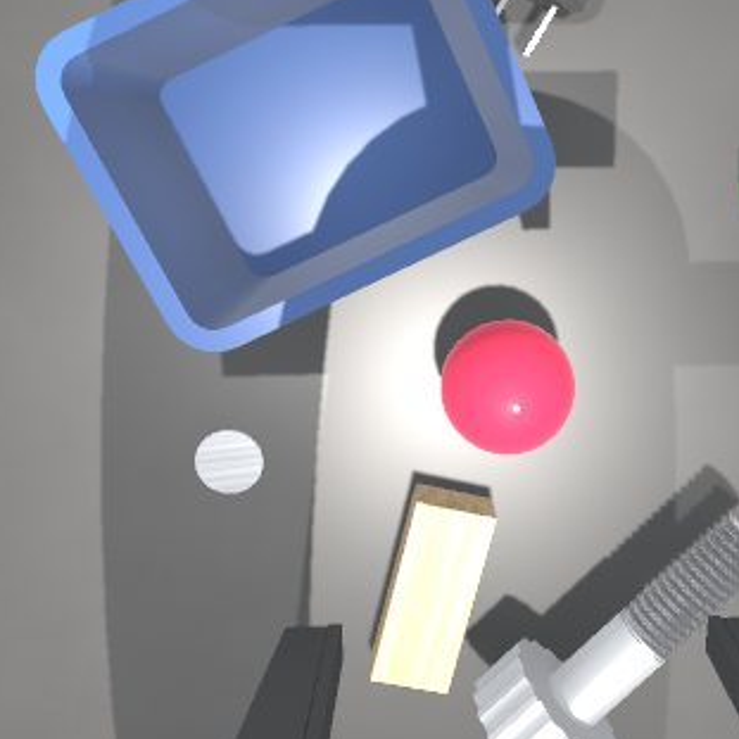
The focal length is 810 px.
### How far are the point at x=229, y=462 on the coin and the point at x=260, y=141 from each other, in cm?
10.1 cm.

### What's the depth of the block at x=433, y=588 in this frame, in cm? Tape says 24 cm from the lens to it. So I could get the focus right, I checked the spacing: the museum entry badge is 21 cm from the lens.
24 cm.

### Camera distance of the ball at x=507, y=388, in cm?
19.9 cm.

